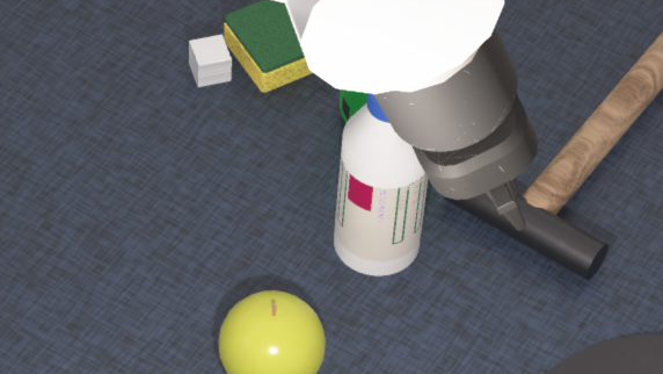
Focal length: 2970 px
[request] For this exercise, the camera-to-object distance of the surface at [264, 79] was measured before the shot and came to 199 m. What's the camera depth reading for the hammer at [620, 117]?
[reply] 197 cm
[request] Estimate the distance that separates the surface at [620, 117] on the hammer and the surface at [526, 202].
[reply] 10 cm
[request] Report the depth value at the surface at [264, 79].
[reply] About 199 cm, going by the photo. Is 199 m a typo?
